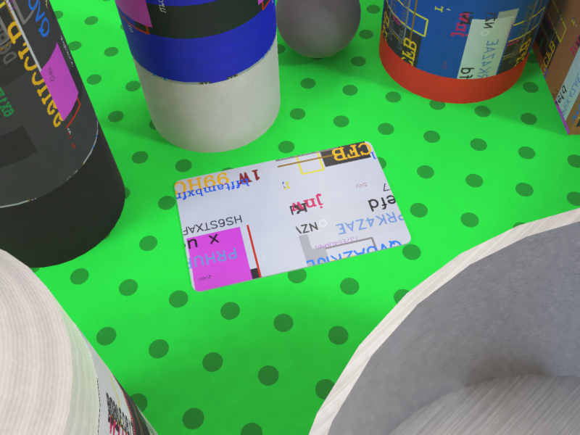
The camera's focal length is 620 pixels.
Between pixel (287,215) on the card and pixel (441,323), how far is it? 113 millimeters
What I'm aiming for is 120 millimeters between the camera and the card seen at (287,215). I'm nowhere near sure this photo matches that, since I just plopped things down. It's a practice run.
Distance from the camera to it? 248 millimeters
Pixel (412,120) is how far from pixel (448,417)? 132 millimeters
